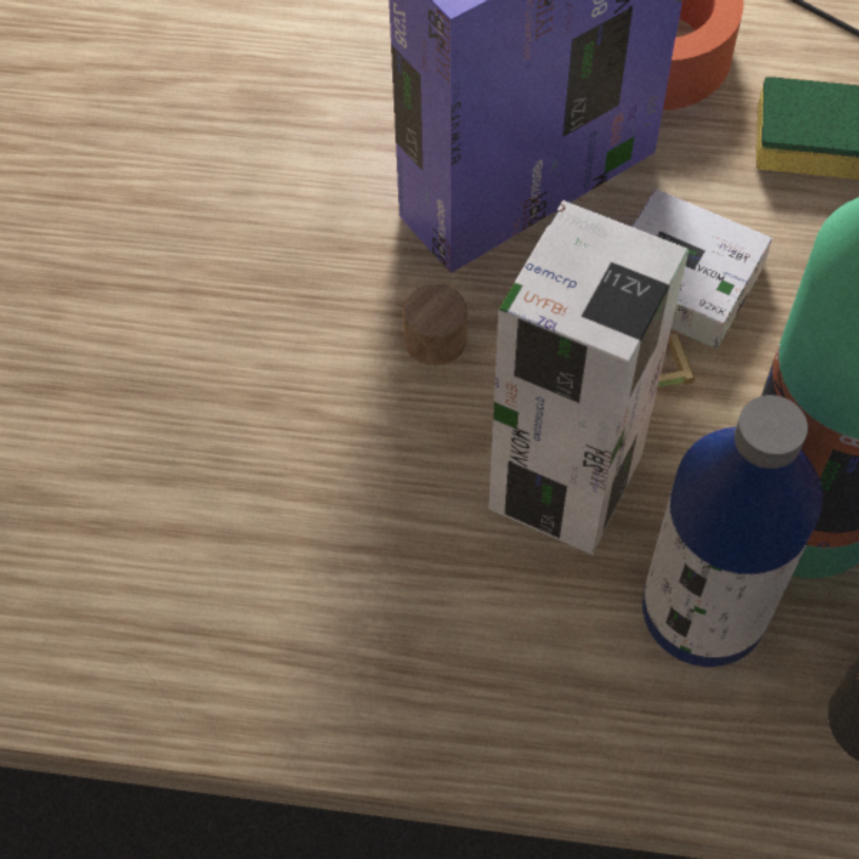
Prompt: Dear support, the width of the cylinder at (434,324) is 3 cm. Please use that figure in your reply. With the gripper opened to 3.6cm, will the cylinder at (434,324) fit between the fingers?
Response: yes

